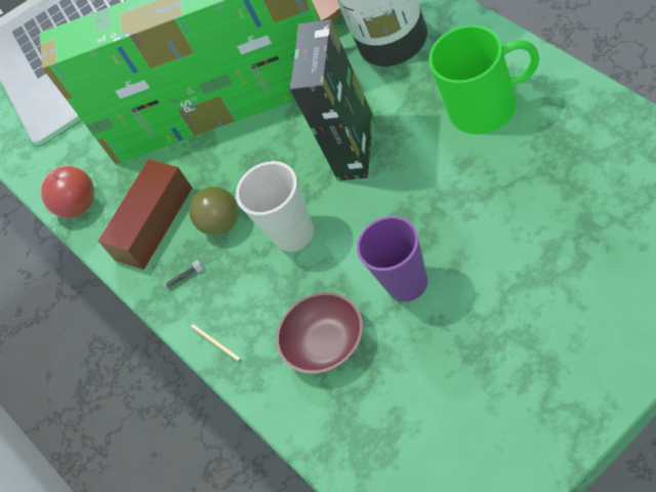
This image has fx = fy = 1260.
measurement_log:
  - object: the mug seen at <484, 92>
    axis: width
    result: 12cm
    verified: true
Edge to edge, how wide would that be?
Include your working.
True size = 12.0 cm, as given
There's nothing to calculate: the width is 12.0 cm.
